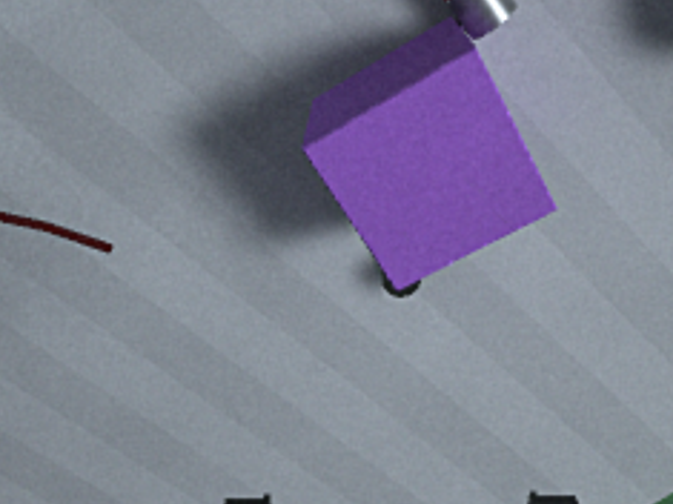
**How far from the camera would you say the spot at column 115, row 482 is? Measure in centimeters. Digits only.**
34.3

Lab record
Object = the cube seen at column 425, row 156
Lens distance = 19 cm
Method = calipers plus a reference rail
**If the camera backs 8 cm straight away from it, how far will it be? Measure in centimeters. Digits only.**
27

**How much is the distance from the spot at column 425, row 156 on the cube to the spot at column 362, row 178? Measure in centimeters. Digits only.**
1.9

